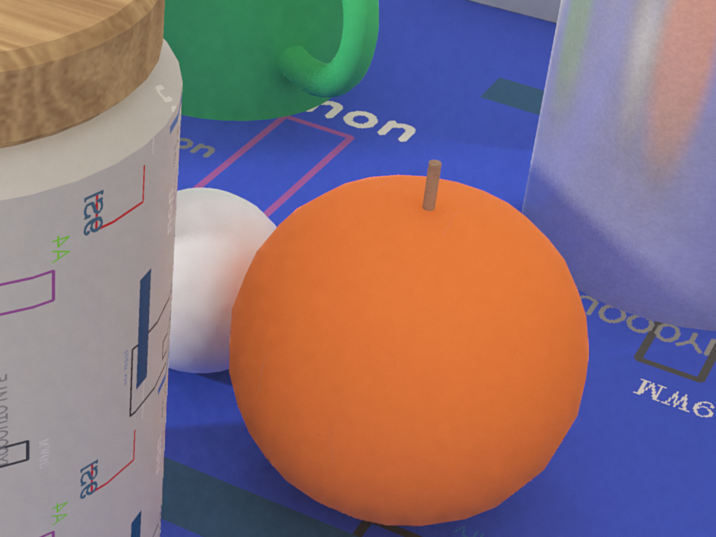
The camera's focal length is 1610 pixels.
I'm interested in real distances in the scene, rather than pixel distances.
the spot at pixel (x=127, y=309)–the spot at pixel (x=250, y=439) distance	11 centimetres
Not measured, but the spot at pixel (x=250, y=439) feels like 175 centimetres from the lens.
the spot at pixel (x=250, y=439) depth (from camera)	36 centimetres
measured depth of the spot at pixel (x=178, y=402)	37 centimetres
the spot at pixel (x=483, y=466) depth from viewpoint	31 centimetres
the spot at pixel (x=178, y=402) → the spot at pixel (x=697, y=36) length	15 centimetres
